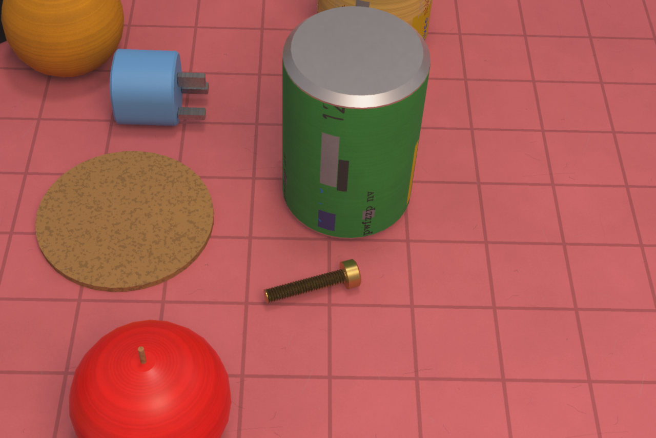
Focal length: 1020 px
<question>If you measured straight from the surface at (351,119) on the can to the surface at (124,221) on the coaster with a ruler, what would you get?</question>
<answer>0.154 meters</answer>
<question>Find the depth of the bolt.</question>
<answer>0.54 meters</answer>
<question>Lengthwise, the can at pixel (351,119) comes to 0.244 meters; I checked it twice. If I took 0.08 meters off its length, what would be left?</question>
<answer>0.164 meters</answer>
